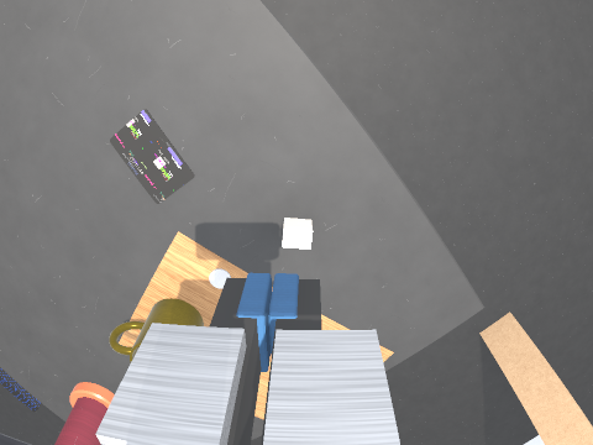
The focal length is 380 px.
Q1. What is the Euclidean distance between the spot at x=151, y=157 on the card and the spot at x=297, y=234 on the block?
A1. 0.166 m

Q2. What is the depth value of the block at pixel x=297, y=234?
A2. 0.368 m

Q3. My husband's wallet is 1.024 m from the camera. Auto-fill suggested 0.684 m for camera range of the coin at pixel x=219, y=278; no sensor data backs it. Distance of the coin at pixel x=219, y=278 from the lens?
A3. 0.417 m

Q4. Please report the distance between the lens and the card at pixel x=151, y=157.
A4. 0.365 m

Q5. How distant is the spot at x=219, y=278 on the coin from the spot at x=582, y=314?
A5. 2.084 m

